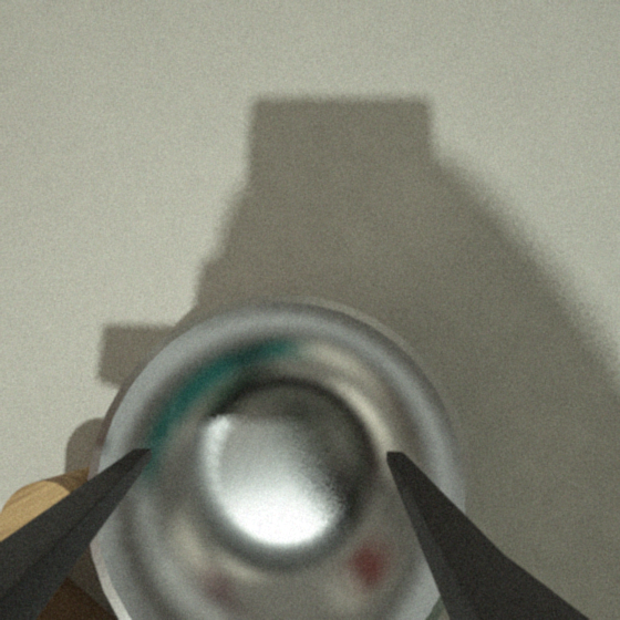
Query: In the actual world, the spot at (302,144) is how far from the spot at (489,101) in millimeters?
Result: 97 mm
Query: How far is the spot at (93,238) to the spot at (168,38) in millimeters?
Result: 112 mm
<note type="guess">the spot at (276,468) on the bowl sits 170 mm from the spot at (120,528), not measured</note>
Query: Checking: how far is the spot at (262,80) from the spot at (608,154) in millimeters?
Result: 173 mm
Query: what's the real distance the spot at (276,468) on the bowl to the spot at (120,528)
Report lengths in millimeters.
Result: 58 mm
